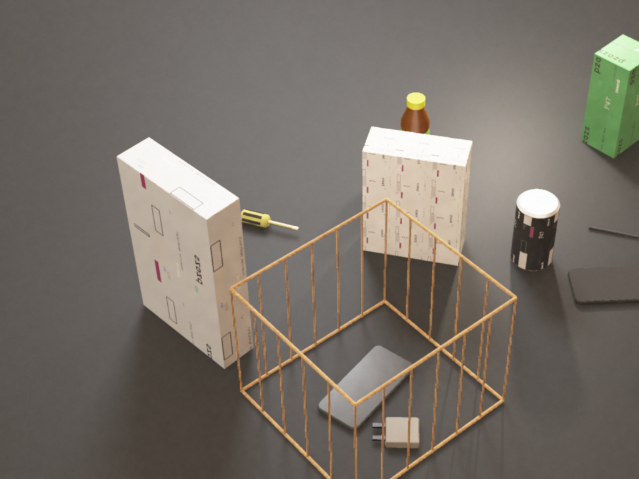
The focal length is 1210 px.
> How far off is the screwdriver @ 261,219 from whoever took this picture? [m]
Roughly 2 meters
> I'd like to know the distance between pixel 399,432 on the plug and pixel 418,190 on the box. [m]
Roughly 0.38 meters
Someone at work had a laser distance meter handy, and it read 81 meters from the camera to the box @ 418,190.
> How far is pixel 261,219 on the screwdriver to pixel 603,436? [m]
Roughly 0.66 meters
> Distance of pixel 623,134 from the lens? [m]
Roughly 2.09 meters
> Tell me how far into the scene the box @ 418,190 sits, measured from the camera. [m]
It looks closer to 1.85 meters, so I'd double-check that 81 meters.
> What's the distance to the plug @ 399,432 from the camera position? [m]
Roughly 1.68 meters
